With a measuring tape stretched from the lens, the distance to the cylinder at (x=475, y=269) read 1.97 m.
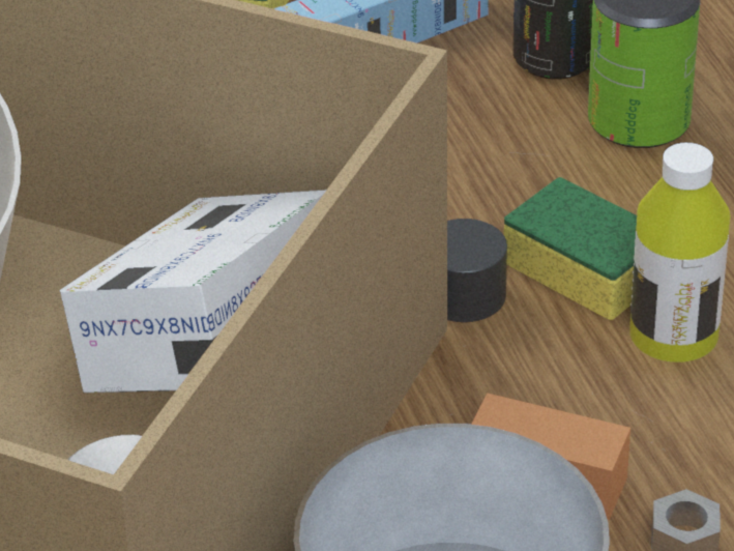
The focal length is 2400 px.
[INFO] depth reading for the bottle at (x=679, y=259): 1.89 m
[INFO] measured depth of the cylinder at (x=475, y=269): 1.97 m
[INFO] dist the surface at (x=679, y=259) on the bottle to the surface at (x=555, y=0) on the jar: 0.4 m
